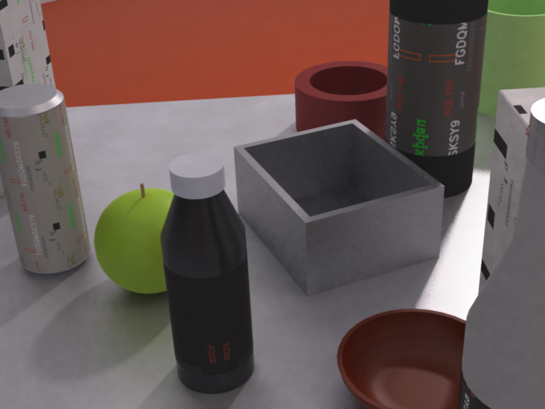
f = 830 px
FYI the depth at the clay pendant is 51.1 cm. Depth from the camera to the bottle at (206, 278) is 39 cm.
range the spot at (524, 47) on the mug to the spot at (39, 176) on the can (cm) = 39.9
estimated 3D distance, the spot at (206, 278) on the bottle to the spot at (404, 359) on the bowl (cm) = 12
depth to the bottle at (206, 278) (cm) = 39
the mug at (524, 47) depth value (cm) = 66.9
